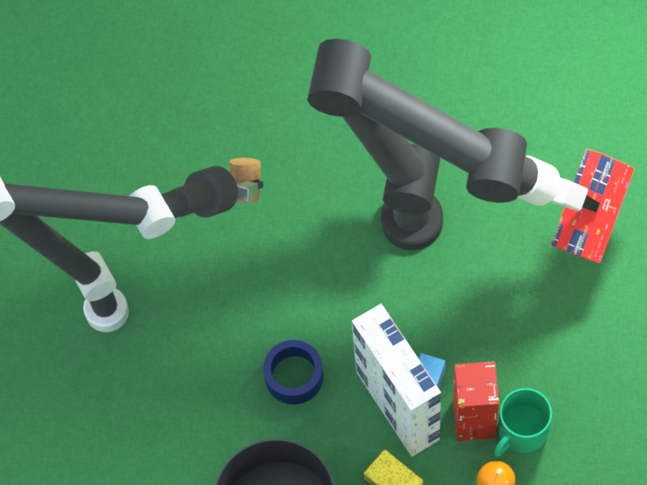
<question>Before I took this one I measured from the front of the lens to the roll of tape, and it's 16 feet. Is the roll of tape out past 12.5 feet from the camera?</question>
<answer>yep</answer>
